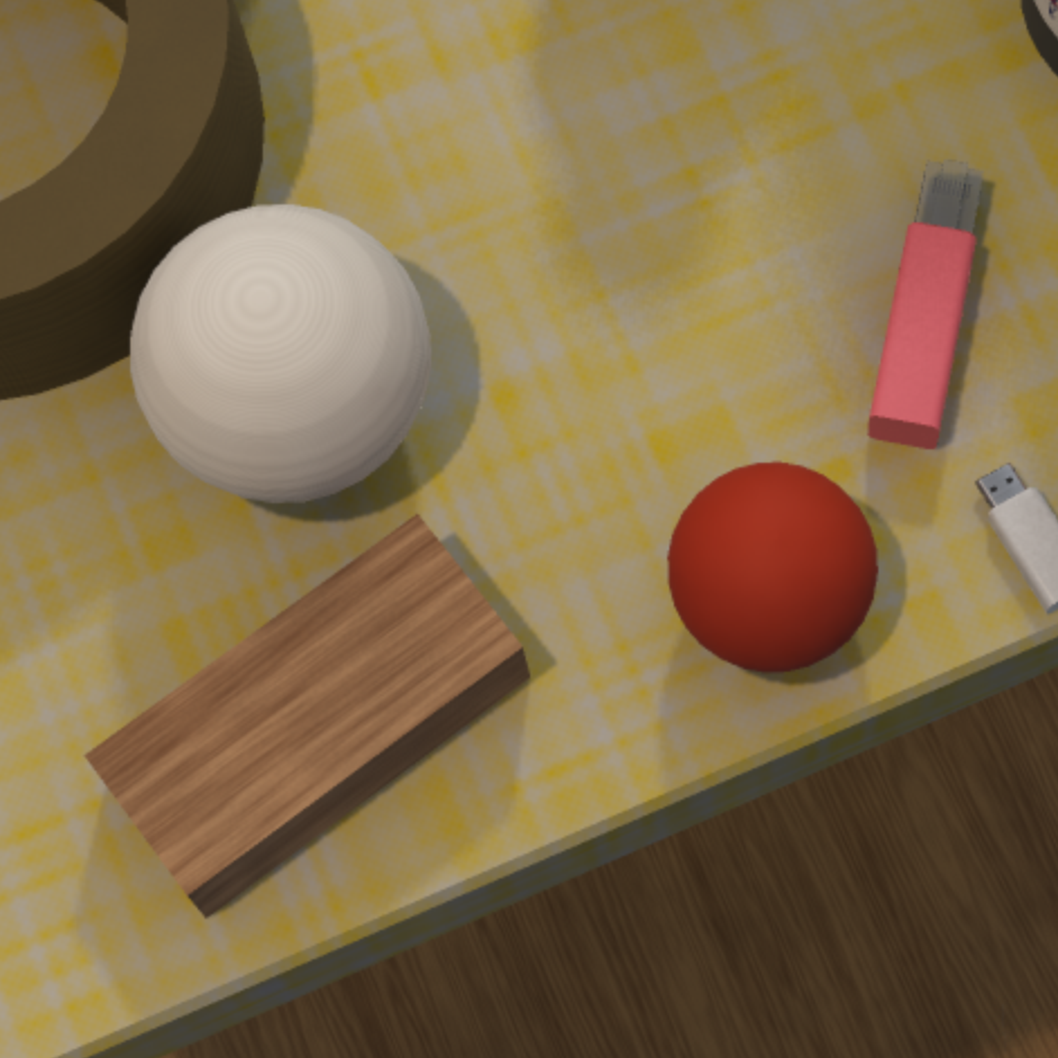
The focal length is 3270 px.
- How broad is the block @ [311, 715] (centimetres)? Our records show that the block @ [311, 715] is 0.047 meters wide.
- 4.7 centimetres
